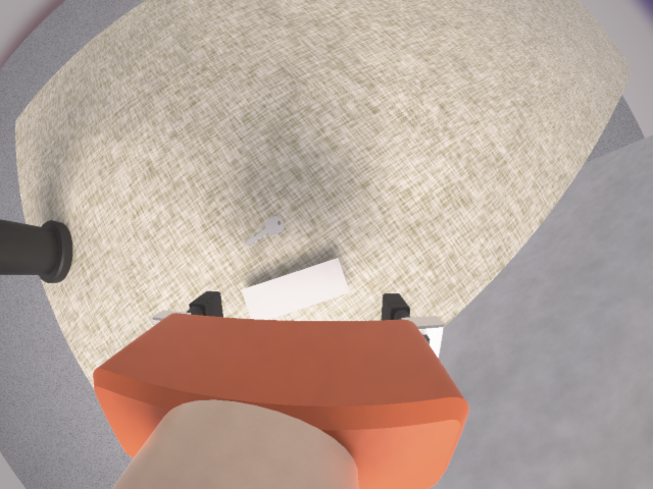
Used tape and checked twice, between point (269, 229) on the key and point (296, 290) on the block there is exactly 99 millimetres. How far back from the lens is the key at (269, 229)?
391 millimetres
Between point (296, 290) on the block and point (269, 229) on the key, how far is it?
99 millimetres
